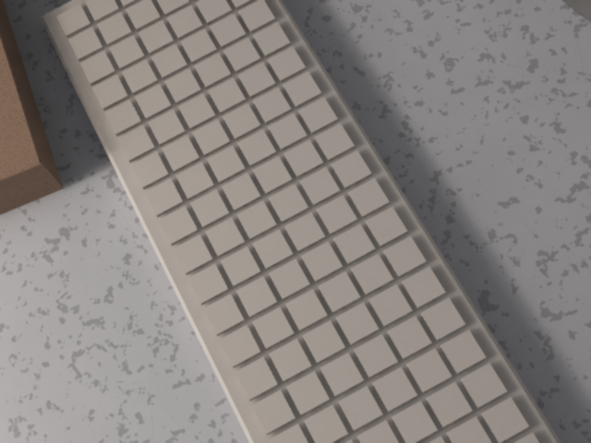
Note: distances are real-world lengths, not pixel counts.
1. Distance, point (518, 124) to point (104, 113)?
approx. 9.1 inches
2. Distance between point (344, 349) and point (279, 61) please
approx. 6.7 inches
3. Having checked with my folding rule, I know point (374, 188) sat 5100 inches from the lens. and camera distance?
It looks closer to 20.7 inches, so I'd double-check that 5100 inches.
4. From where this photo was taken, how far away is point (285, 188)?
approx. 21 inches
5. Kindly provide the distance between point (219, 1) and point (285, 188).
approx. 5 inches
